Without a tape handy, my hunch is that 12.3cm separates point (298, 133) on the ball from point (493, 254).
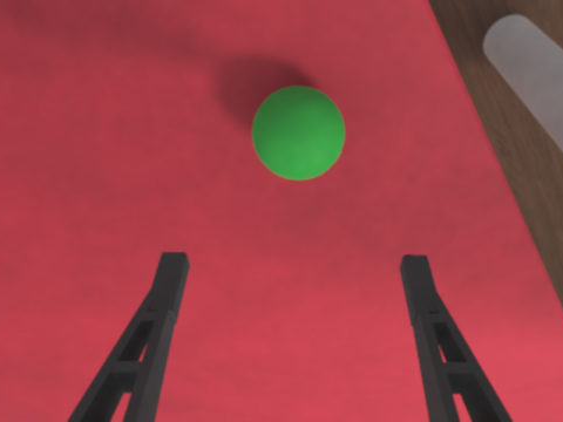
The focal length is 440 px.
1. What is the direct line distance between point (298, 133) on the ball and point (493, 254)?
~18.3cm
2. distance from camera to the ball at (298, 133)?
~18.2cm
